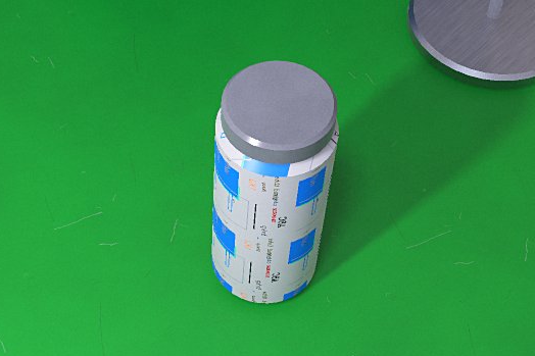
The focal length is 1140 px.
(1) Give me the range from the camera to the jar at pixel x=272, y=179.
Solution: around 55.8 cm
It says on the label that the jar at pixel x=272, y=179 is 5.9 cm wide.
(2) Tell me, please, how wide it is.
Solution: 5.9 cm
